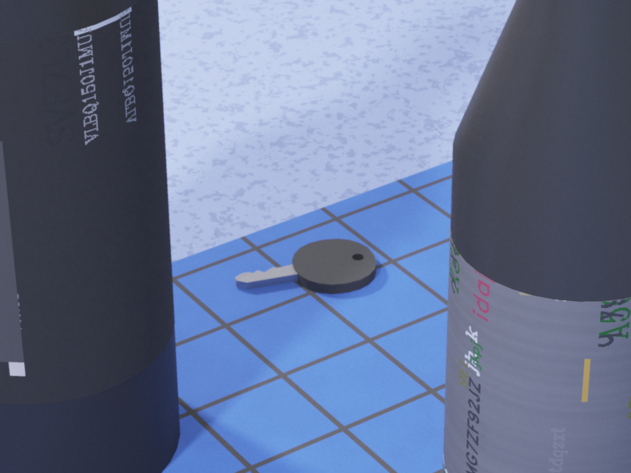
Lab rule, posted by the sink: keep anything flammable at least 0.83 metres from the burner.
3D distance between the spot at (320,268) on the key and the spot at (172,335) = 0.1 metres
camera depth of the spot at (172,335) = 0.62 metres
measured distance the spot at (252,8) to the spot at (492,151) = 0.41 metres
